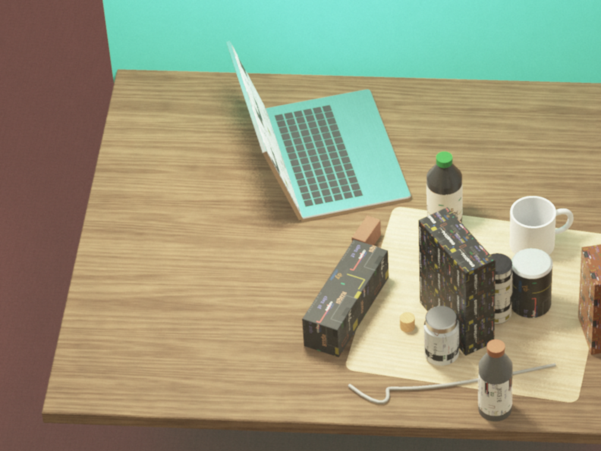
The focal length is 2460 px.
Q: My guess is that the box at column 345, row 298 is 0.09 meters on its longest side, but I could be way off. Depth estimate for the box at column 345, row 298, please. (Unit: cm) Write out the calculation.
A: Physical span ~ 22.6 cm
Edge pixels: (313, 349), (377, 247)
Apparent span = sqrt((377 - 313)**2 + (349 - 247)**2) = 120 px
Distance = focal length * physical span / apparent span = 2460 * 22.6 / 120 = 463.3 cm
